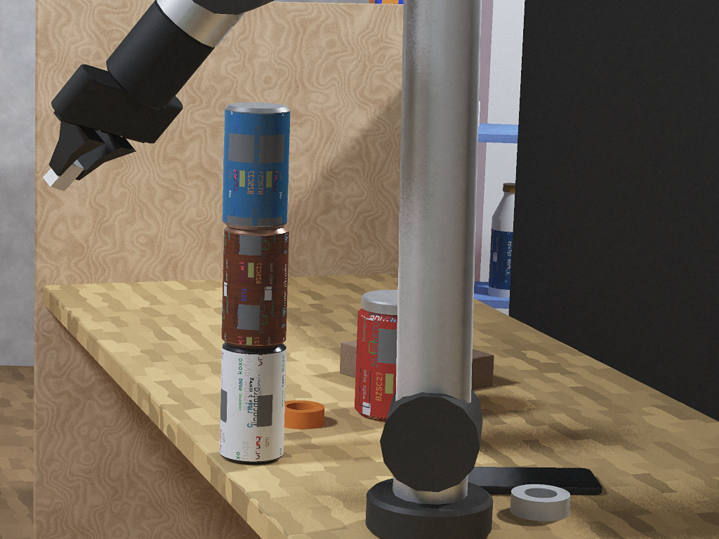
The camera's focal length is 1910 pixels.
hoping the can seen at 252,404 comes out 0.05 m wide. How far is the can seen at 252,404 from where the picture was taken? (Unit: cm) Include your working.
Physical size ~ 6.5 cm
Opposite edges: (220, 402), (284, 404)
Size in pixels = sqrt((284 - 220)**2 + (404 - 402)**2) = 64 px
Distance from the camera = focal length * physical size / size in pixels = 1910 * 6.5 / 64 = 194.0 cm
